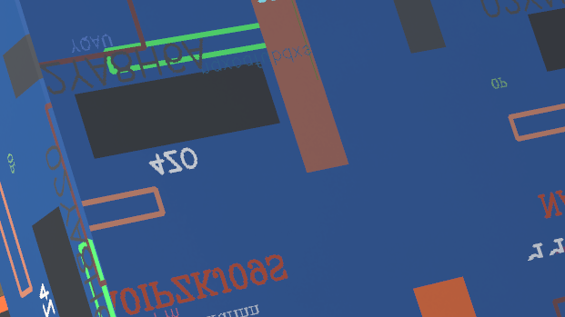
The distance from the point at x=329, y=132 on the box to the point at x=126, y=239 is 6.9 cm.
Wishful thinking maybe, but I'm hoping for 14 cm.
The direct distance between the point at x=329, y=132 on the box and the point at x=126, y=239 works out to 6.9 cm.
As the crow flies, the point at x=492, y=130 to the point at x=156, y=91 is 10 cm.
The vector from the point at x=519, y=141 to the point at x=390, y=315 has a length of 6.9 cm.
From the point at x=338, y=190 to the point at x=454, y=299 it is 4.2 cm.
